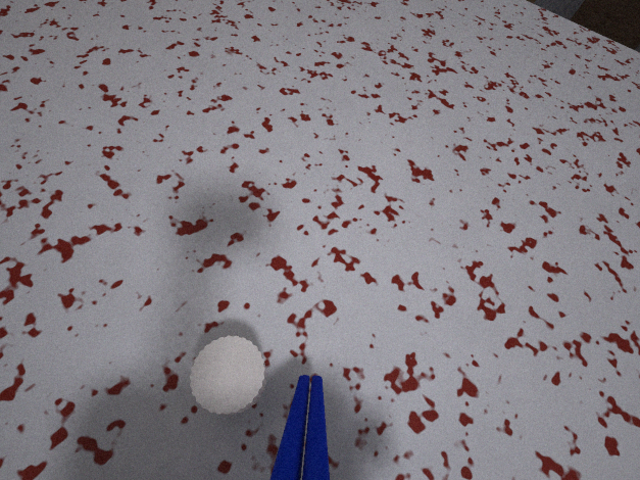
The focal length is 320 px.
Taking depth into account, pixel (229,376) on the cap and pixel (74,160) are 16.5 centimetres apart.
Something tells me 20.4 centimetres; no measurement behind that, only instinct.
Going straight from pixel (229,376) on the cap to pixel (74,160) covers 16.5 centimetres.
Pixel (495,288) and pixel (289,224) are 12.4 centimetres apart.
